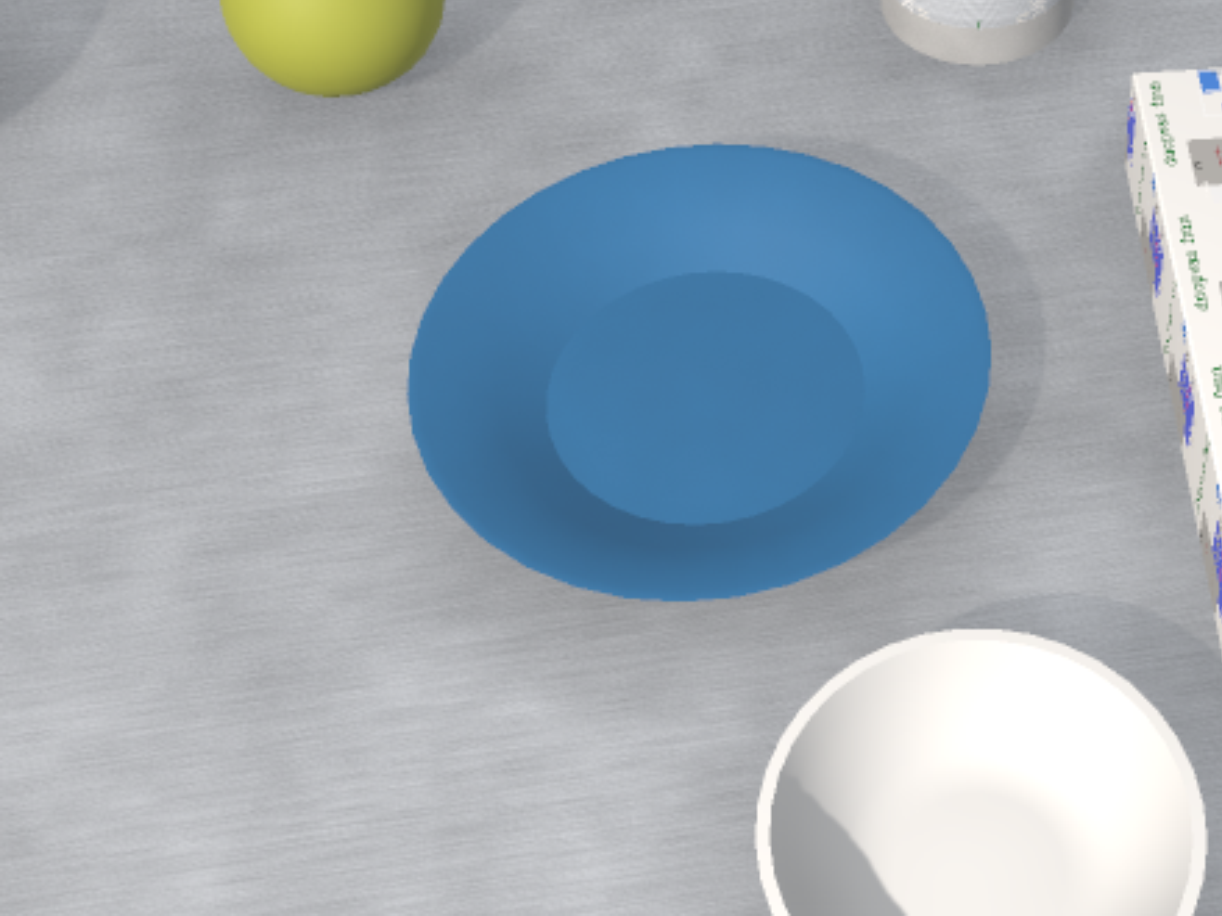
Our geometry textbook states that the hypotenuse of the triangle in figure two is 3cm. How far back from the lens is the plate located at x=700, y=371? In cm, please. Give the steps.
True size ≈ 14.8 cm
Endpoints: (410, 373), (989, 373)
Size in the image = 989 - 410 = 579 px
Focal length ≈ 2130 px
Distance = focal length × true size / size in the image = 2130 × 14.8 / 579 = 54.4 cm
